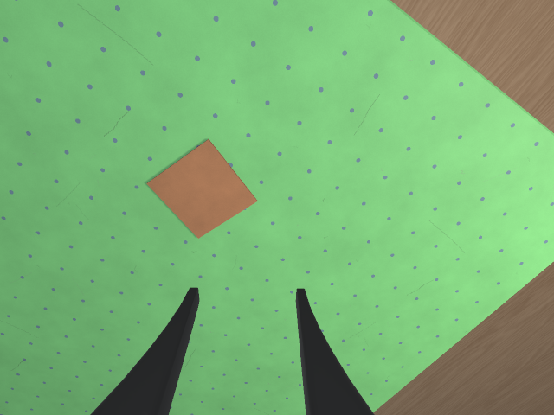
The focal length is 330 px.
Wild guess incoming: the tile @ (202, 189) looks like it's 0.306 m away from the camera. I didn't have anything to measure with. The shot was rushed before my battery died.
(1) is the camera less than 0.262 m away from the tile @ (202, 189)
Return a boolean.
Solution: false
